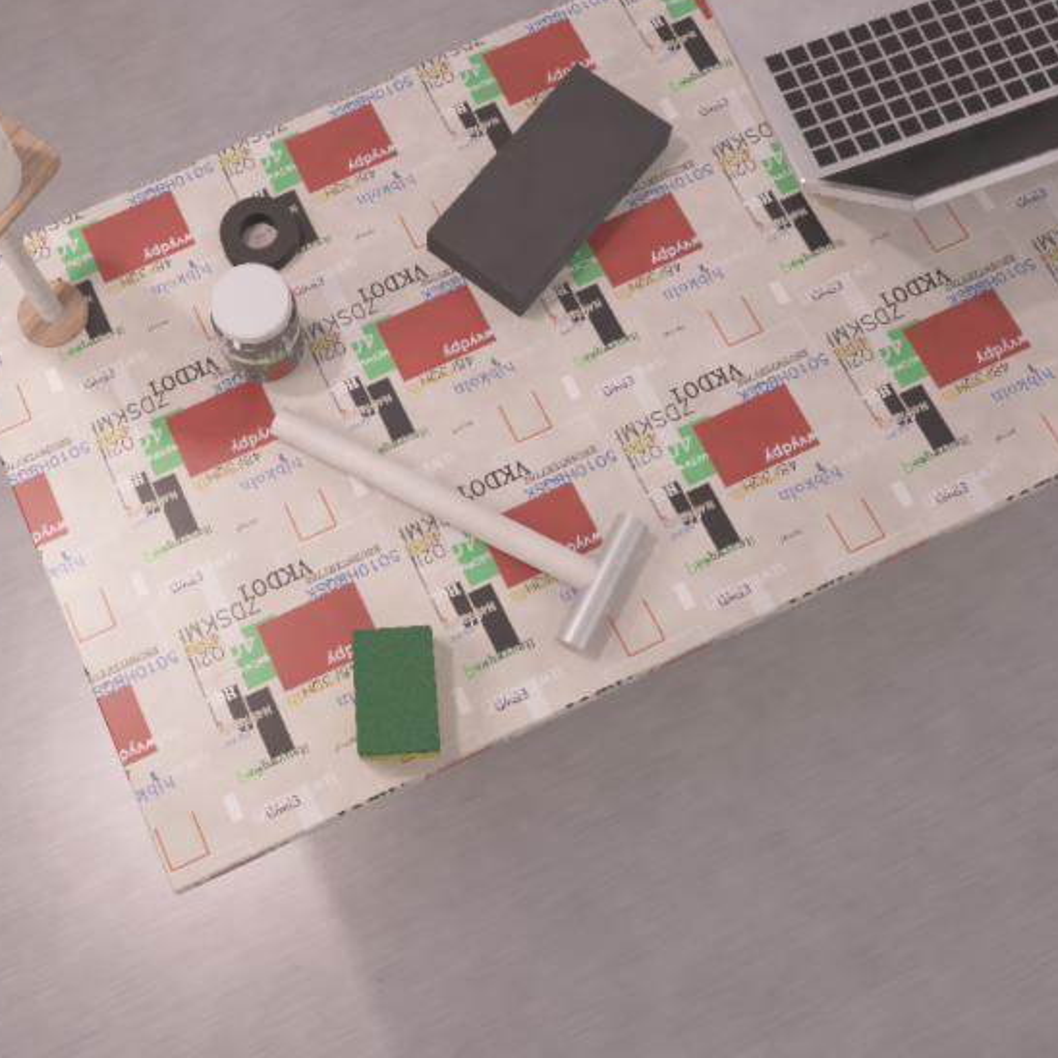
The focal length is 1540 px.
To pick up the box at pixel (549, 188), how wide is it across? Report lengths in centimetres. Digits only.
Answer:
10.3
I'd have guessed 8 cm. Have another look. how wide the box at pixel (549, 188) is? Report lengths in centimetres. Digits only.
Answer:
10.3
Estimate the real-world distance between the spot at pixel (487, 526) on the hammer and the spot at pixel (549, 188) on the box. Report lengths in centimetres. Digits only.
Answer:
28.6
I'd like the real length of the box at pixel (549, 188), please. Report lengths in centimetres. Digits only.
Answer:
20.7
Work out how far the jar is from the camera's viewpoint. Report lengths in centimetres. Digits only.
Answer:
115.9
